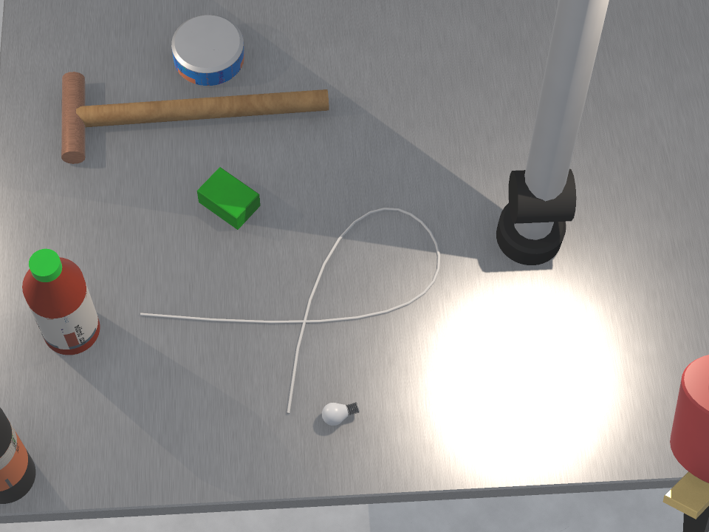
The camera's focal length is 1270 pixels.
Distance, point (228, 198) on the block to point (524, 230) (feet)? 1.1 feet
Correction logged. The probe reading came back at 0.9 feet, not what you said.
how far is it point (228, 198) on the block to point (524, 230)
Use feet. 0.9 feet
